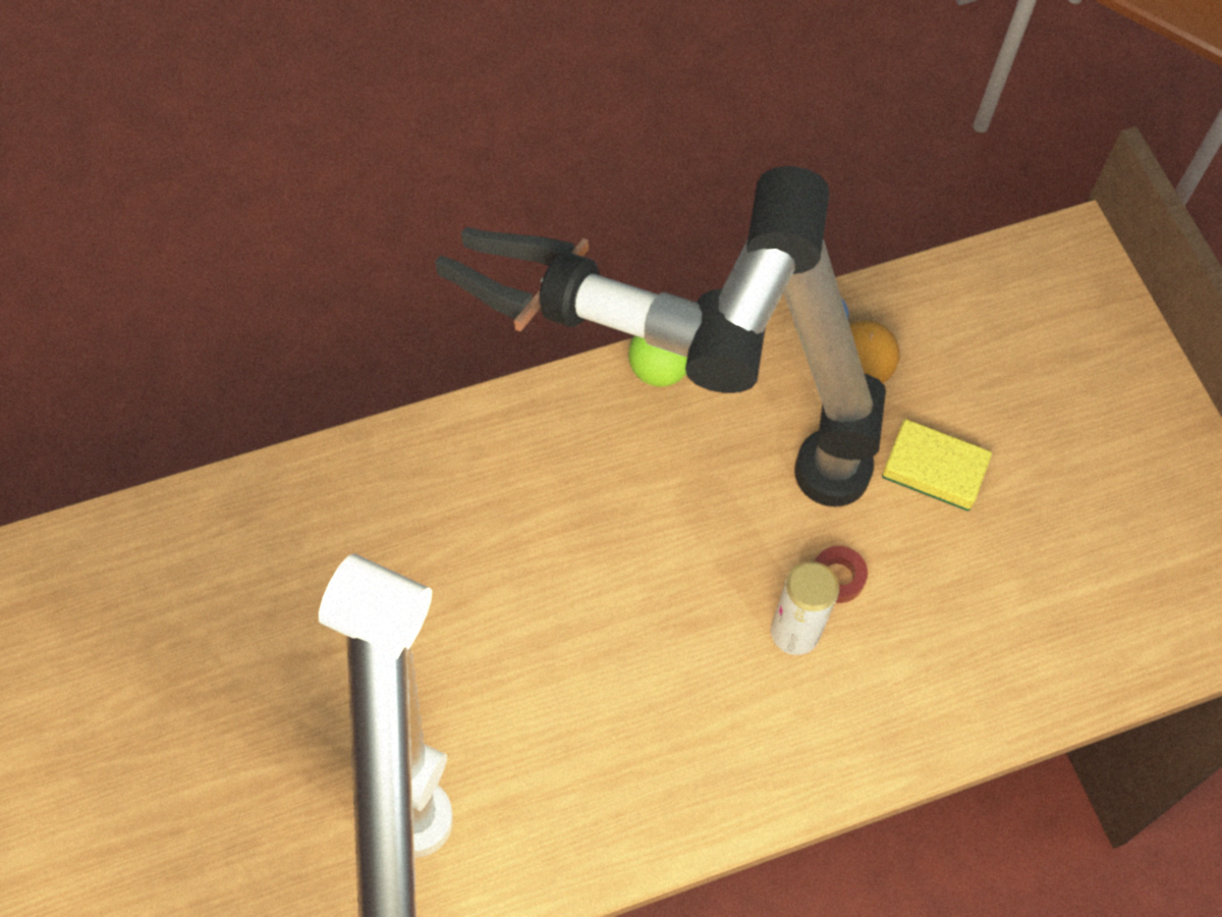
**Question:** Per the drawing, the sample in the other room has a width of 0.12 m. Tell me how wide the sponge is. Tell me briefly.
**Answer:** Probably around 0.07 m.

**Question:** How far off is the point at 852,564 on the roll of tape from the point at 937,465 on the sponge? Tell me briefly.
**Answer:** Looks like 0.15 m.

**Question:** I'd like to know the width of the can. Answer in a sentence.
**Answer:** My estimate is 0.05 m.

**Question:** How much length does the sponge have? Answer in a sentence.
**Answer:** It measures roughly 0.1 m.

